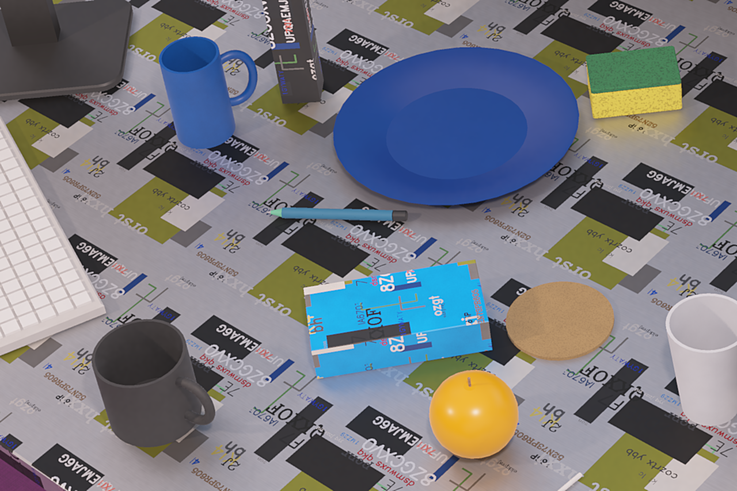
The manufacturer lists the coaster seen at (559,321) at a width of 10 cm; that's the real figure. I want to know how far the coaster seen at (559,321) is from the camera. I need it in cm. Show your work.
Actual size: about 10.0 cm (given)
Edge pixels: (505, 320), (614, 320)
Size in the image = 614 - 505 = 109 px
Focal length: about 2140 px
Distance from the camera = focal length * actual size / size in the image = 2140 * 10.0 / 109 = 196.3 cm
